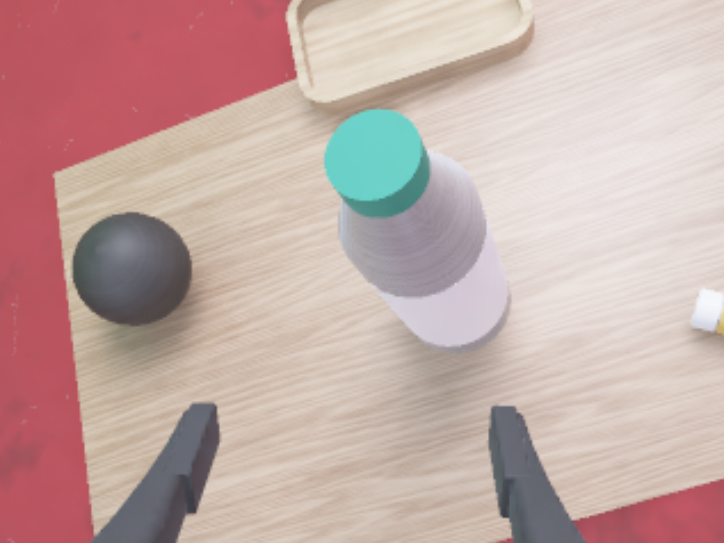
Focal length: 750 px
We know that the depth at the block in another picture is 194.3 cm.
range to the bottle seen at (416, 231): 23.9 cm
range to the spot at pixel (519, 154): 37.4 cm
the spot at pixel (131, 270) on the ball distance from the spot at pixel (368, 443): 13.7 cm
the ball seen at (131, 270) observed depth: 35.5 cm
